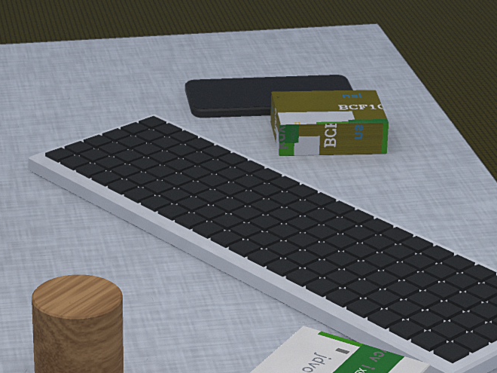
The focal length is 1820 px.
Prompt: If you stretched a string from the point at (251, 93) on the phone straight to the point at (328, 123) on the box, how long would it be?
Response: 12.3 centimeters

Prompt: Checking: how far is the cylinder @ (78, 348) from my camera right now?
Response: 107.3 centimeters

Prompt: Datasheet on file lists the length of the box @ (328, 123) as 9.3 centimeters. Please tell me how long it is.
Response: 9.3 centimeters

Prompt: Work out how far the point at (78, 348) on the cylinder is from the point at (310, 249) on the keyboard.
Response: 25.3 centimeters

